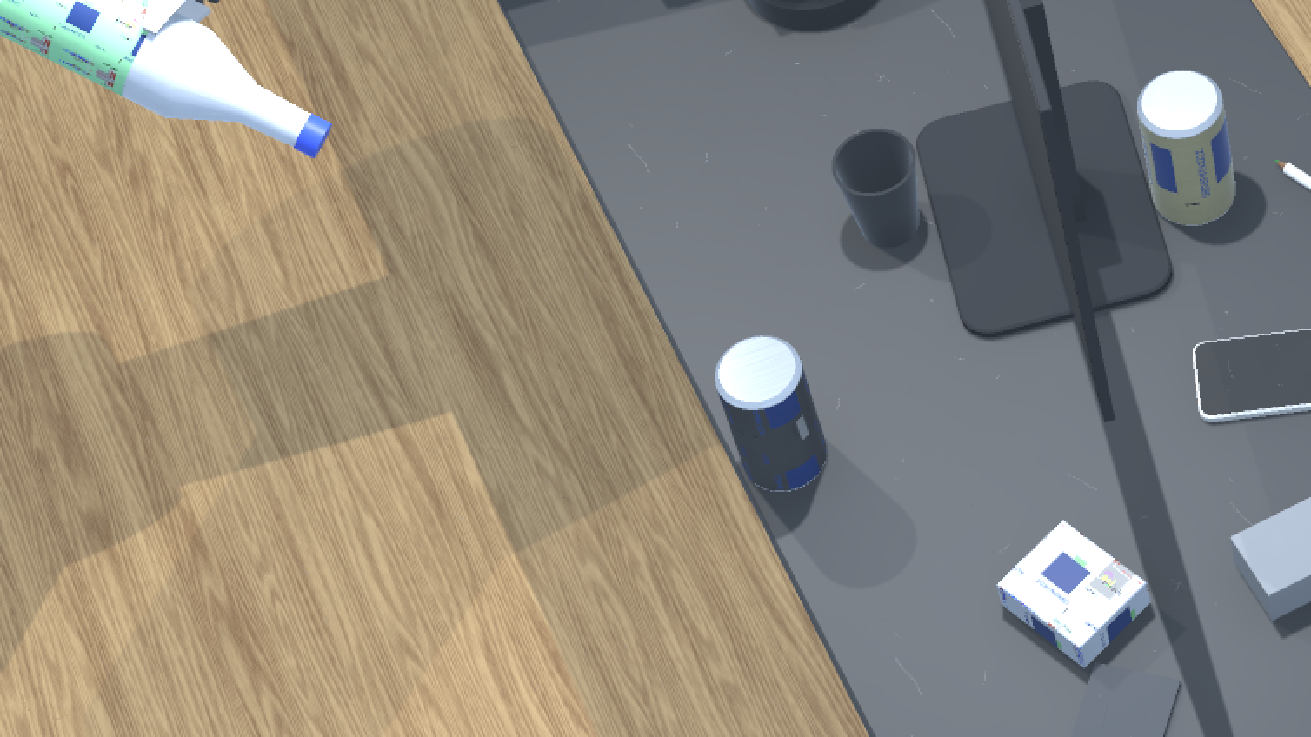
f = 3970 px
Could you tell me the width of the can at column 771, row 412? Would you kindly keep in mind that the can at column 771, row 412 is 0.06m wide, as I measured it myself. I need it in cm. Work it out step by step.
True size = 6.0 cm (from the question)
So the width is 6.0 cm.
